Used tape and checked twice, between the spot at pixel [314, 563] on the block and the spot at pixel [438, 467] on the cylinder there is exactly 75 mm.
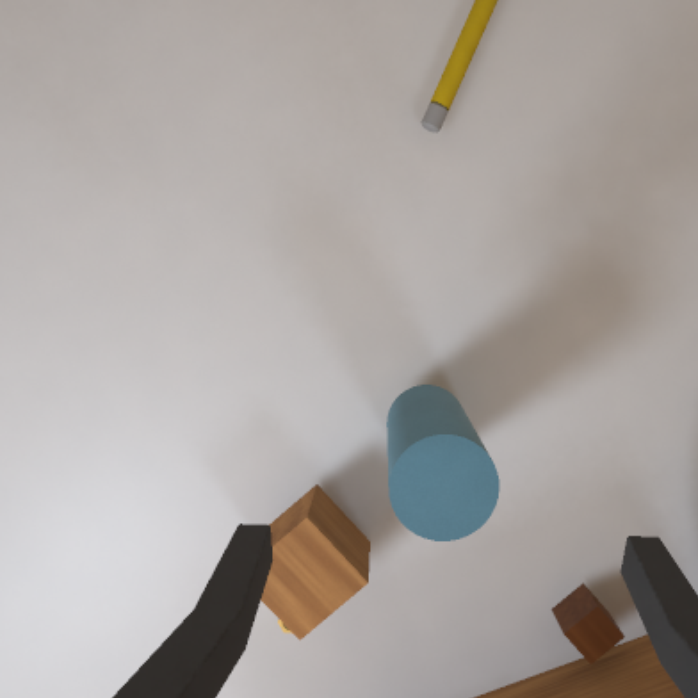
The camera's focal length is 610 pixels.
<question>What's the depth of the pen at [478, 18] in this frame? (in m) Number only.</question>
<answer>0.218</answer>
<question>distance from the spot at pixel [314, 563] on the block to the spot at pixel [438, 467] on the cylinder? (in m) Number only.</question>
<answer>0.075</answer>
